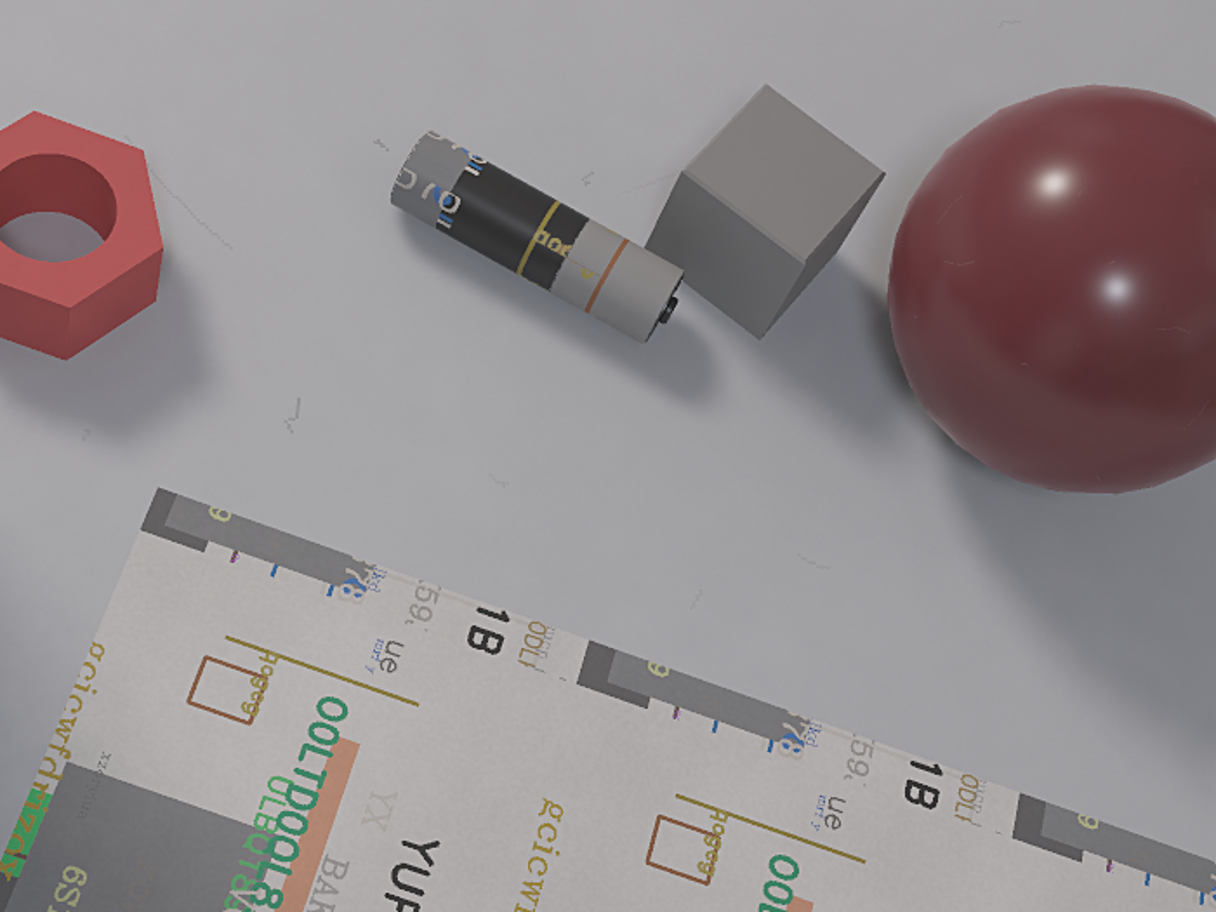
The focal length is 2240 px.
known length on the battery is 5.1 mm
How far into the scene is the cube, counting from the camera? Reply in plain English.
It's roughly 36.9 cm from the lens.
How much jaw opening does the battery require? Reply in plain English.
Something like 1.4 cm.
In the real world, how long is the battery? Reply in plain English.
I think there's been a mix-up: it looks like 5.1 cm, not 5.1 mm.
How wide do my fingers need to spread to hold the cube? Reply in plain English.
2.9 cm, roughly.
